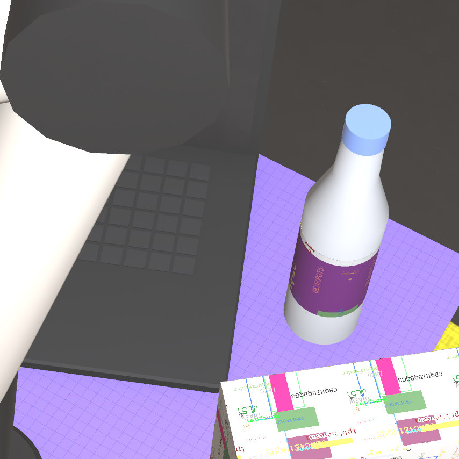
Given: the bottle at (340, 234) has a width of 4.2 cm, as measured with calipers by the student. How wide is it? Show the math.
Real span: about 4.2 cm (as stated)
So the width is 4.2 cm.
